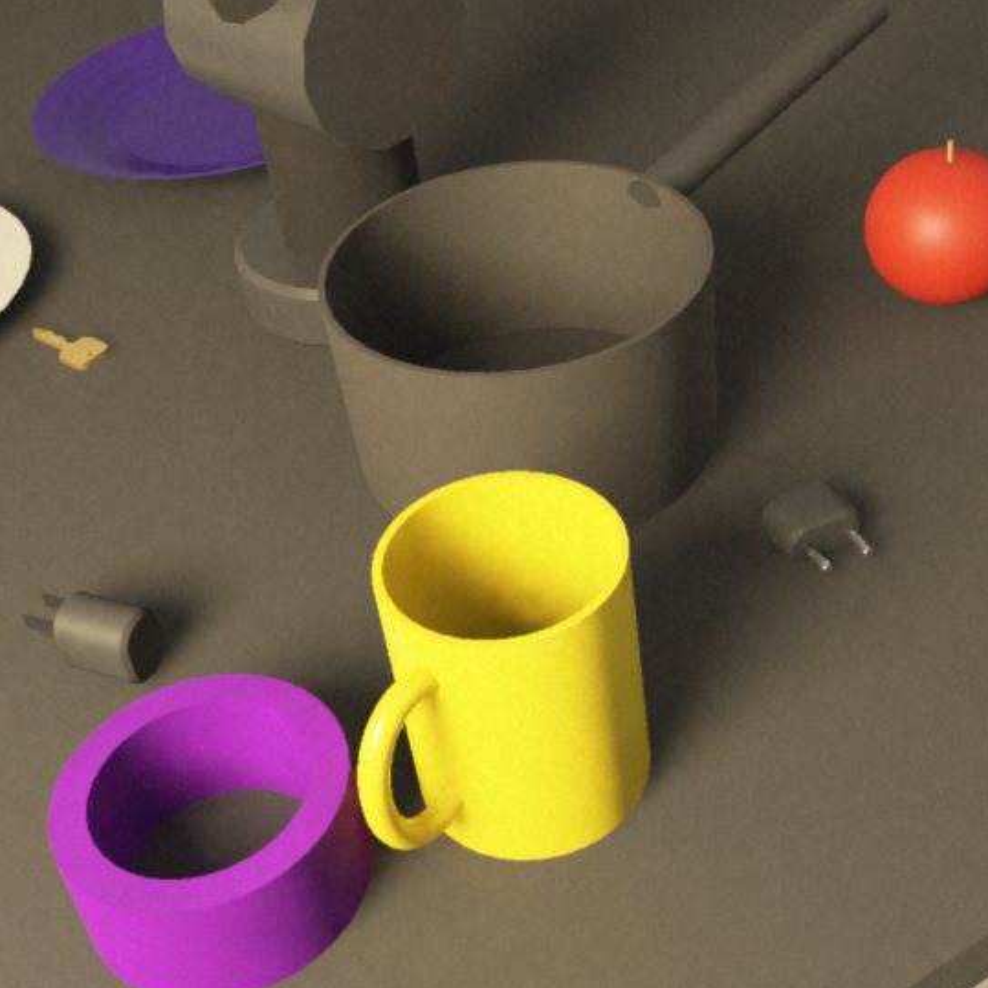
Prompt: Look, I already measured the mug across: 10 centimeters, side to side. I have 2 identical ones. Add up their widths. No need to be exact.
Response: Going by the figure you gave, it's 20 centimeters.

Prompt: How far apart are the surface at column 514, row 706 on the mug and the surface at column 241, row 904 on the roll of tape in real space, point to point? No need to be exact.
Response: It comes to 12 centimeters.

